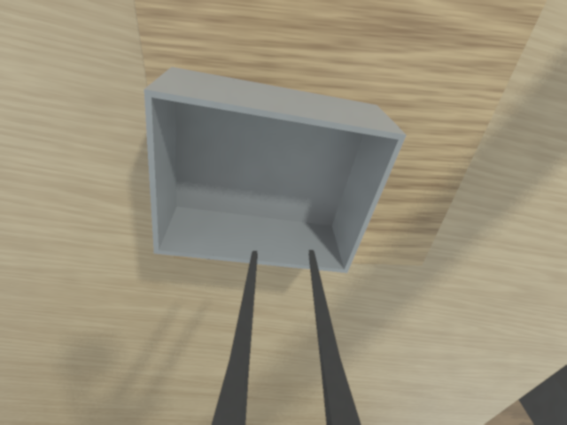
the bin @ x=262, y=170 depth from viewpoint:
261 millimetres
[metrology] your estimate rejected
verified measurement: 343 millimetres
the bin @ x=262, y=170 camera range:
343 millimetres
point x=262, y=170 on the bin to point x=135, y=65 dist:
152 millimetres
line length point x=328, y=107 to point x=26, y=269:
440 millimetres
